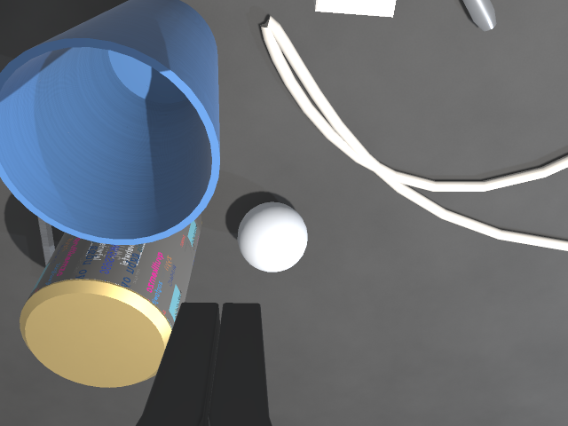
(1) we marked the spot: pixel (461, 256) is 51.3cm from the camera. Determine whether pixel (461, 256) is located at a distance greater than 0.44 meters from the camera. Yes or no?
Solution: Yes
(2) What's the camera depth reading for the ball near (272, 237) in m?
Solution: 0.437 meters
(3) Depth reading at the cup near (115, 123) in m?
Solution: 0.386 meters
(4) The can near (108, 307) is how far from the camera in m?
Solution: 0.347 meters
